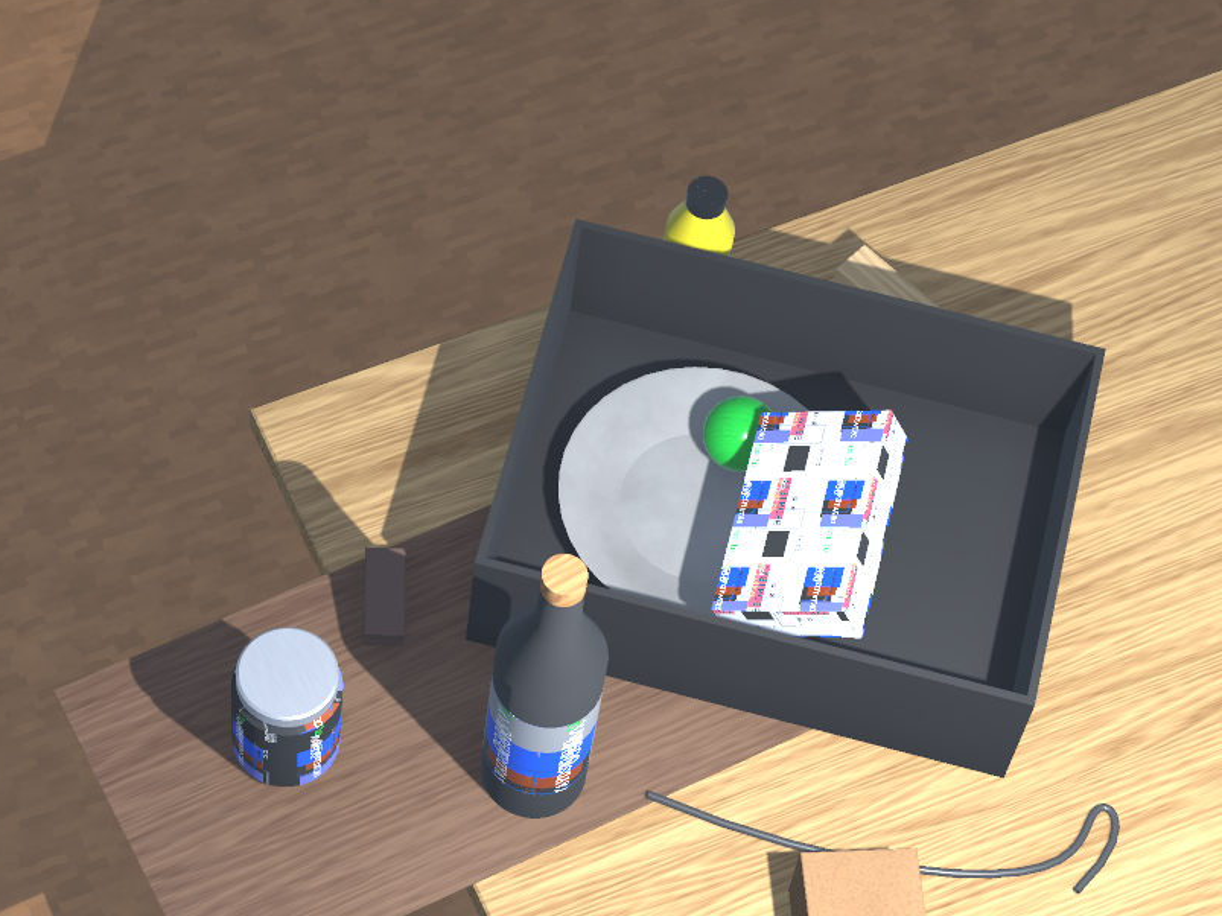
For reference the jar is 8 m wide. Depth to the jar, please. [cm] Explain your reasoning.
8 m can't be right, so I'll go by the picture.
True span: about 7.6 cm
Opposite edges: (232, 706), (341, 706)
Apparent span = 341 - 232 = 109 px
Focal length: about 3650 px
Distance from the camera = focal length * true span / apparent span = 3650 * 7.6 / 109 = 254.5 cm
